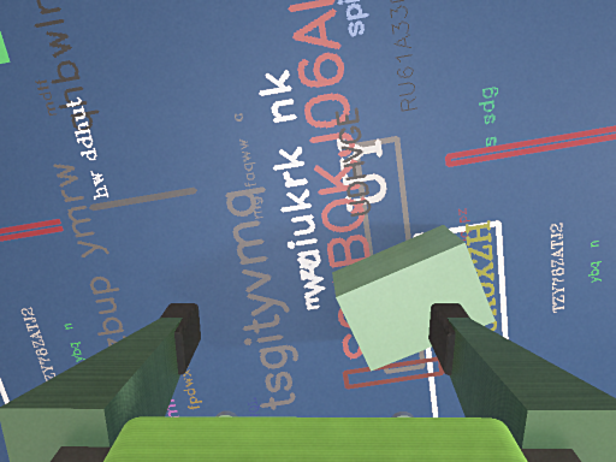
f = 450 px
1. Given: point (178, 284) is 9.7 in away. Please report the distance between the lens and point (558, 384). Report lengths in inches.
3.4
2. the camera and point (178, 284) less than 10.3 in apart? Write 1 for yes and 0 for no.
1
